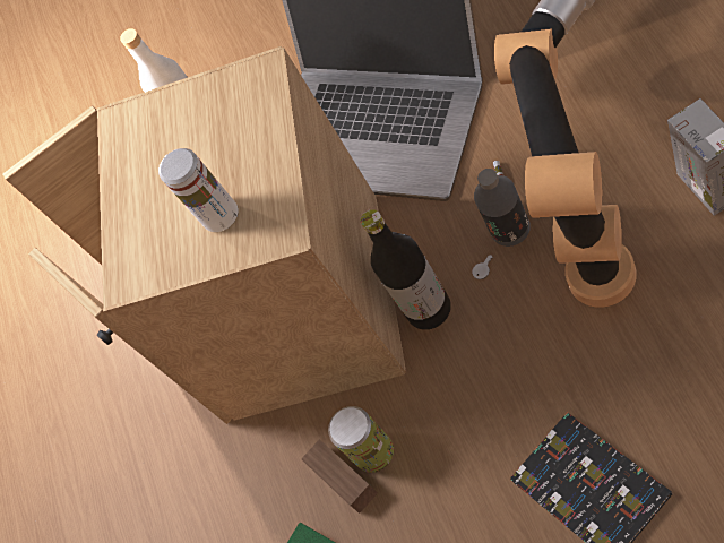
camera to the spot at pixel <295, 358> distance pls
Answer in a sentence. Relative to the camera, the spot at pixel <295, 358> sits at a depth of 1.78 meters.
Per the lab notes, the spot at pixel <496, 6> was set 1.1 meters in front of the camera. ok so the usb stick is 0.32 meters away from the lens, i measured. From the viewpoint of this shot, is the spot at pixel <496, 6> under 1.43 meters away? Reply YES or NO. YES
